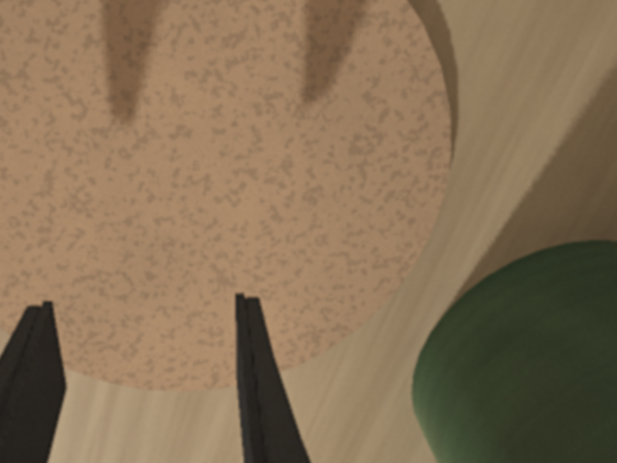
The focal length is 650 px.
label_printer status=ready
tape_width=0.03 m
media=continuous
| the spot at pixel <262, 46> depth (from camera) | 0.113 m. |
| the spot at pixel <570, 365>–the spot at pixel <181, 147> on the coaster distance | 0.081 m. |
